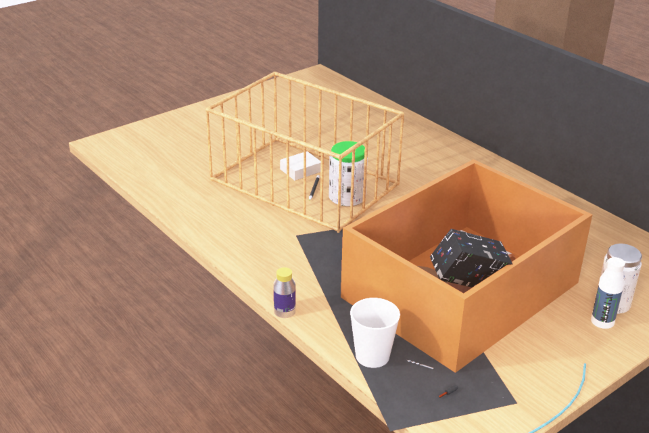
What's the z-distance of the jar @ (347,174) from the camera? Around 6.7 feet
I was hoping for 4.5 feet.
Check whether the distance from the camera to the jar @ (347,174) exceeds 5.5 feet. Yes
